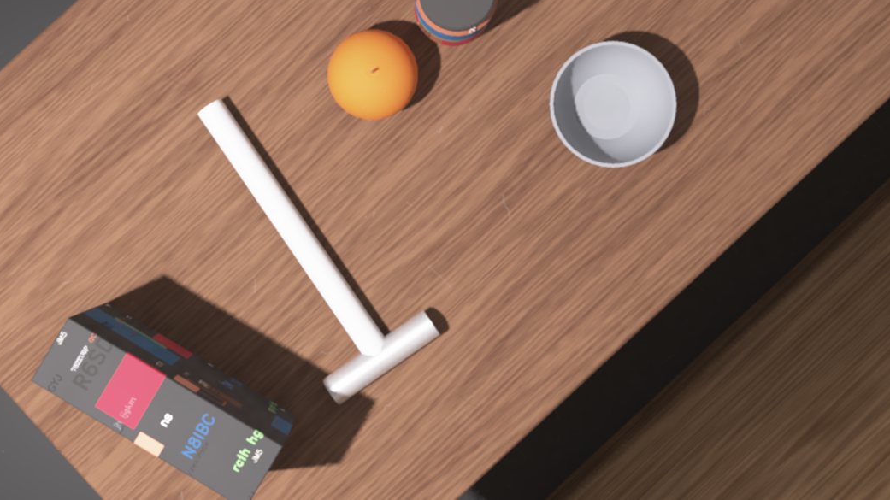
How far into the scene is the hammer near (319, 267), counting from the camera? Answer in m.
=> 1.44
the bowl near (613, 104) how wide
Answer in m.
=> 0.11
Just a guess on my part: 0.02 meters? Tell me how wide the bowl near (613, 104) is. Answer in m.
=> 0.11
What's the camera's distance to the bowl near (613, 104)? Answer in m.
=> 1.46
